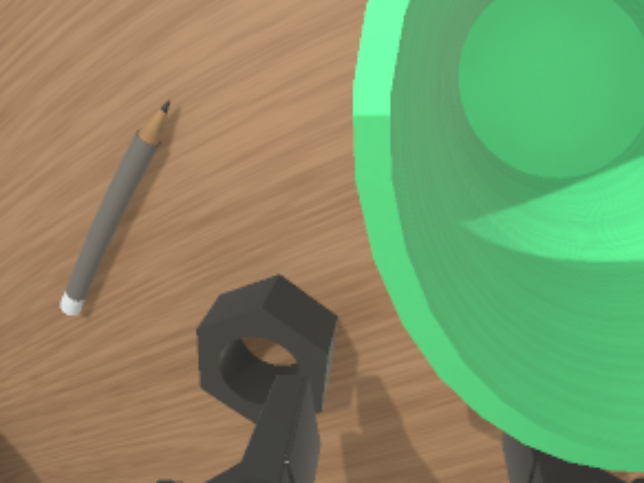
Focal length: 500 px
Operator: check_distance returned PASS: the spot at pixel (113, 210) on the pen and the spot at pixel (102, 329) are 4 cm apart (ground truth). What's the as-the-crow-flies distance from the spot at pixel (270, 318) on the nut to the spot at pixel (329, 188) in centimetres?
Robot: 2.9 cm
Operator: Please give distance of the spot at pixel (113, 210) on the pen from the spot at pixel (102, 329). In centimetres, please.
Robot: 4 cm
